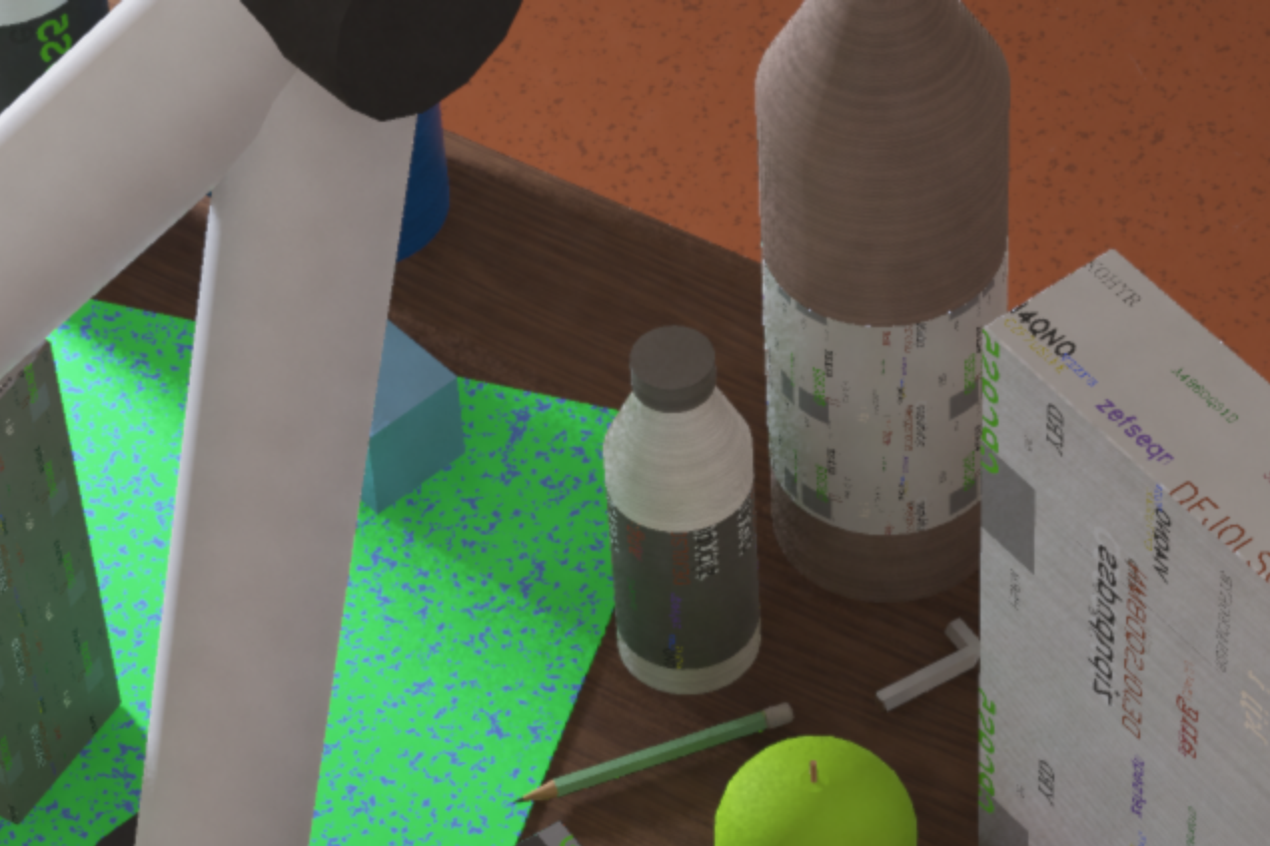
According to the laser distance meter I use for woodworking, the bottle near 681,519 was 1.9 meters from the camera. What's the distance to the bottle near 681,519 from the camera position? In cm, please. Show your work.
Depth: about 190.0 cm (given)
There's nothing to calculate: the depth is 190.0 cm.
